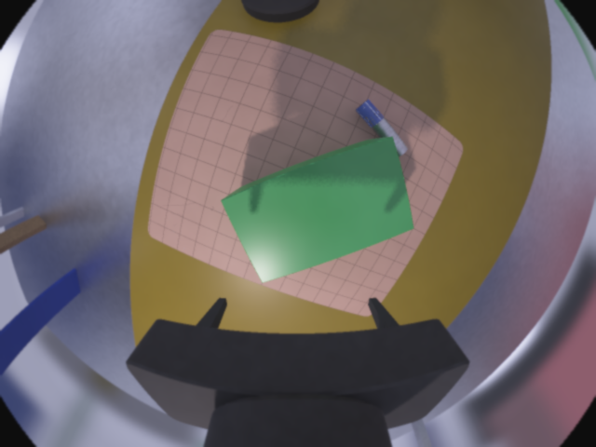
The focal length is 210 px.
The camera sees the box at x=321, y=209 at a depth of 0.161 meters.
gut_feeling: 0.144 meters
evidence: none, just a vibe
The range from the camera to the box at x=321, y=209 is 0.161 meters.
